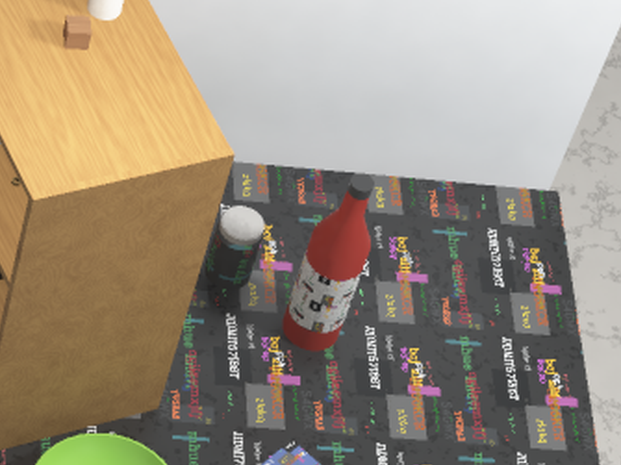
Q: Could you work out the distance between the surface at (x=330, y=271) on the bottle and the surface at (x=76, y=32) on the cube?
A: 0.53 m
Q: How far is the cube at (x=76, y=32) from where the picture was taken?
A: 3.37 m
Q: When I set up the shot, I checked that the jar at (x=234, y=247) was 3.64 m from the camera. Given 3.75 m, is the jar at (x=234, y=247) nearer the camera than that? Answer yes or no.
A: yes
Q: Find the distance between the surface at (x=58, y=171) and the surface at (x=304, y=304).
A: 0.57 m
